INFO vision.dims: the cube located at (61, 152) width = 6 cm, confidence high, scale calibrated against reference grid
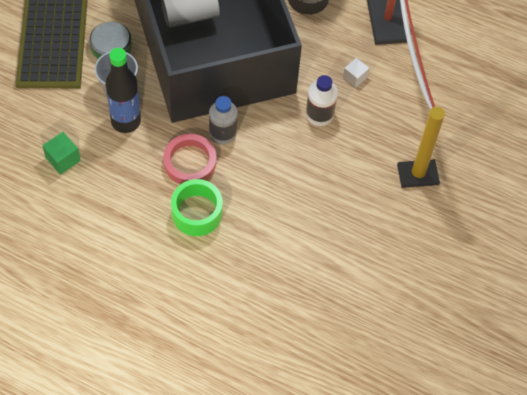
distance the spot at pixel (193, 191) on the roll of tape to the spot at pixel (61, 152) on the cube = 27 cm.
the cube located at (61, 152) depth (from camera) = 231 cm.
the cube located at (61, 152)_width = 6 cm.
